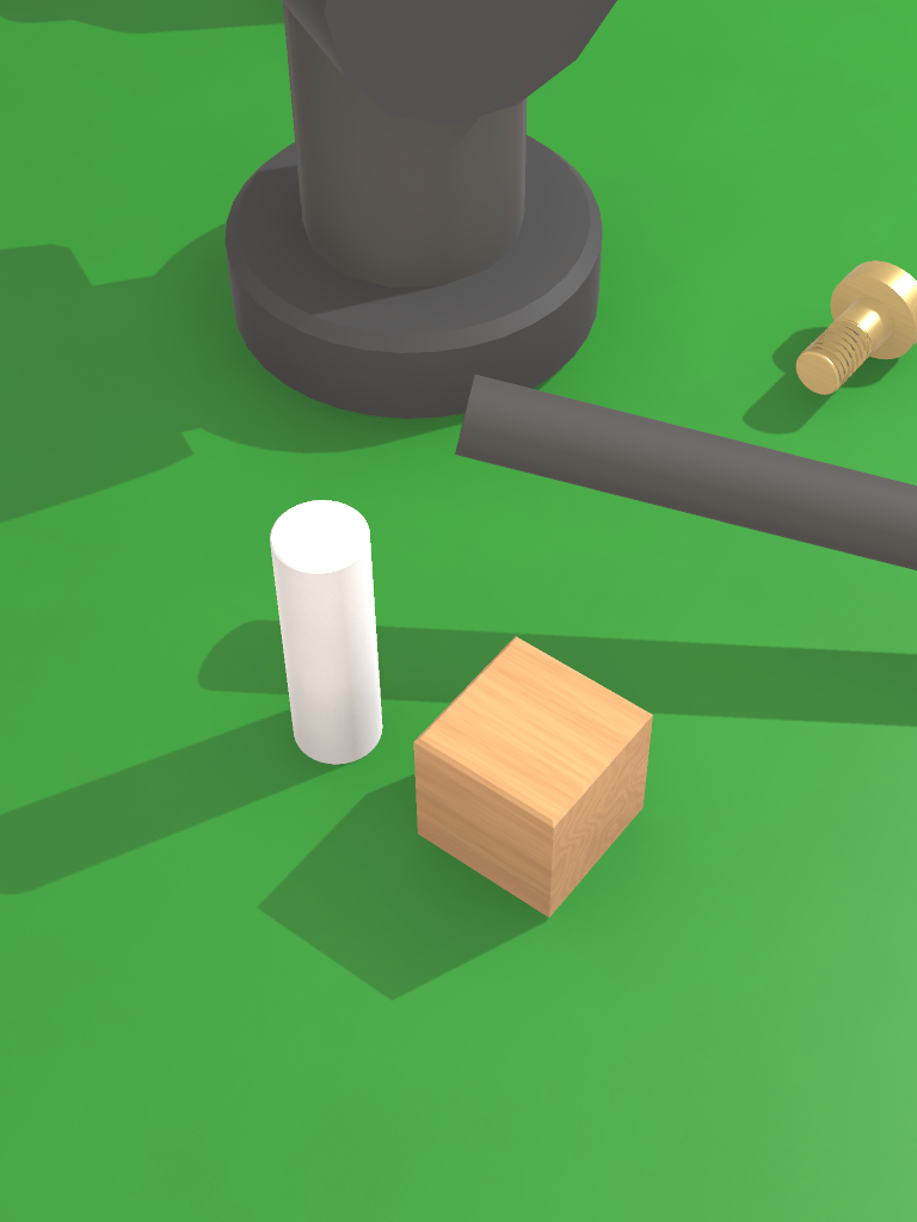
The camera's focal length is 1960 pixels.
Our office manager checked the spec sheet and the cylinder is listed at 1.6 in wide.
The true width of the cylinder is 1.6 in.
